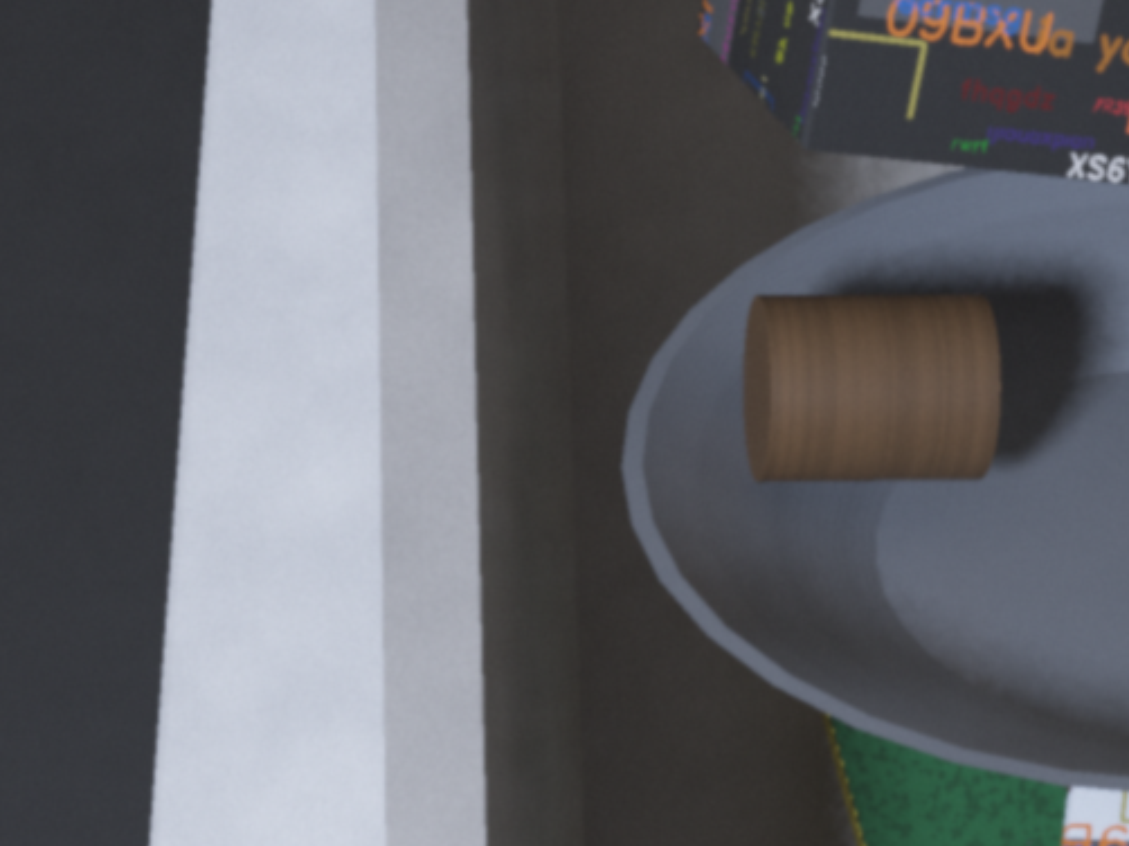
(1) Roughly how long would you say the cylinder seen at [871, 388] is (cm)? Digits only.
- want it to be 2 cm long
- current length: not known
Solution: 3.8
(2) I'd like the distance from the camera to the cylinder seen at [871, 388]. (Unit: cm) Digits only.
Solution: 47.7
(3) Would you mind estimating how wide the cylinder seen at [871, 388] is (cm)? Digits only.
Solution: 2.7
